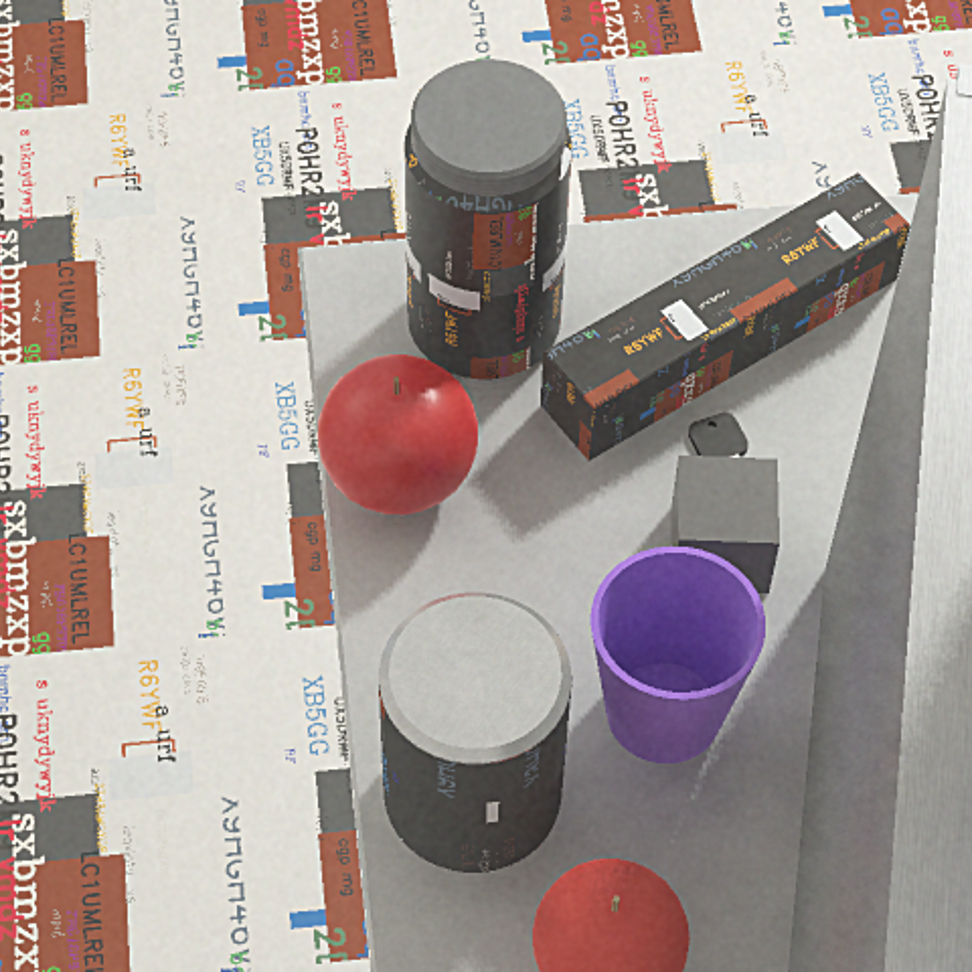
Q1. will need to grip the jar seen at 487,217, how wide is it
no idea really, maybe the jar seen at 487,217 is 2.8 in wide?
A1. around 2.7 in

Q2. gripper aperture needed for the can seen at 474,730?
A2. around 2.8 in

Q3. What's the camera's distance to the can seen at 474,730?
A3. around 37.8 in

